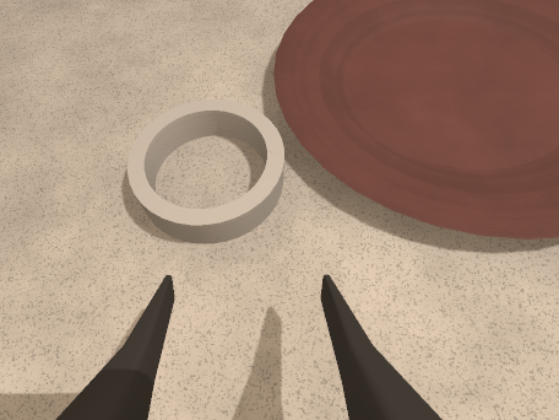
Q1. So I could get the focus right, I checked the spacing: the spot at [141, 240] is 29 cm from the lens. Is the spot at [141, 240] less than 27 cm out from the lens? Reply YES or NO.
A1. NO.

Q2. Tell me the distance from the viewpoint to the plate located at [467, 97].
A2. About 36.8 cm.

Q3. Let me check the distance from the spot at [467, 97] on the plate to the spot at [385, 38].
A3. About 11 cm.

